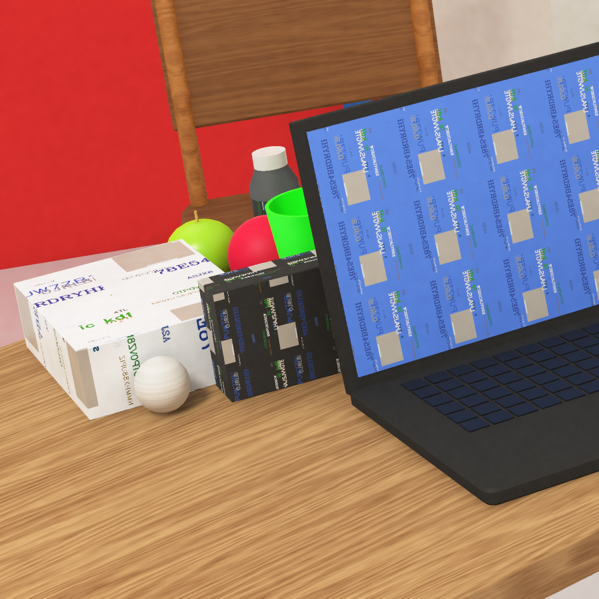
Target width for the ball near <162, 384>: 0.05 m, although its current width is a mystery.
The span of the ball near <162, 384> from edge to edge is 0.04 m.
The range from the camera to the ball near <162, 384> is 1.64 m.
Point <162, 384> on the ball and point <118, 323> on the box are 0.08 m apart.
